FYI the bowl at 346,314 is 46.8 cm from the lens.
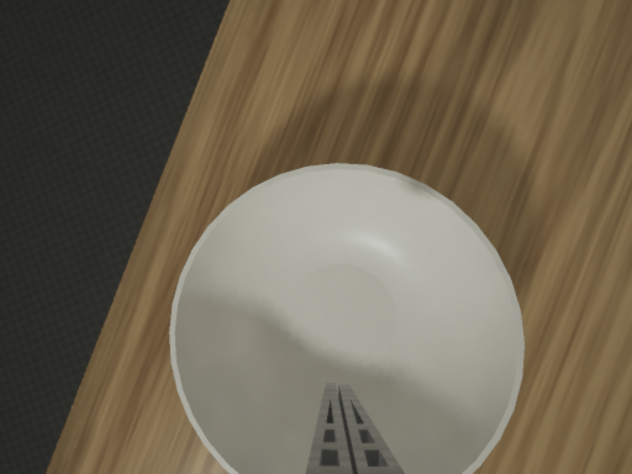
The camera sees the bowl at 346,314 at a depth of 46.8 cm.
